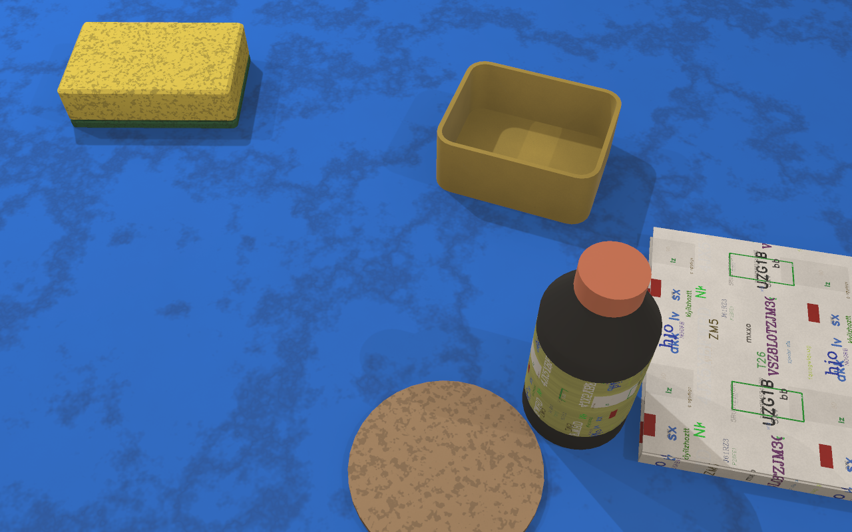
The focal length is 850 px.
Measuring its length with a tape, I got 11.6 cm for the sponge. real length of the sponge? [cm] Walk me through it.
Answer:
True size = 11.6 cm (given)
No estimate is needed, so the answer is 11.6 cm.
